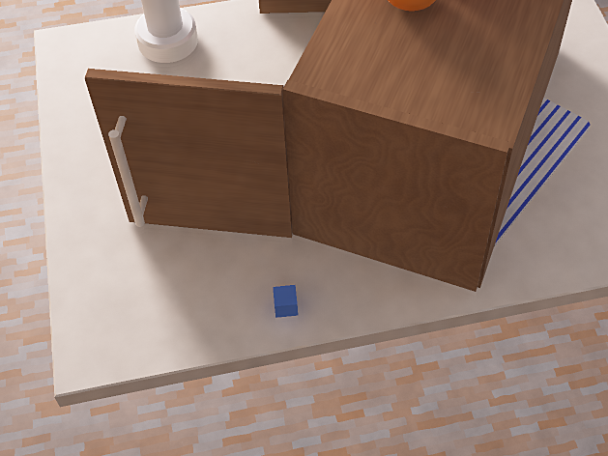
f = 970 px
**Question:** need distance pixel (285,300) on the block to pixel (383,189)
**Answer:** About 17.6cm.

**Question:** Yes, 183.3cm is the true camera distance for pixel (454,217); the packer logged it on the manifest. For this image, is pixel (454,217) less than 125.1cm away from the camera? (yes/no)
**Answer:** No.

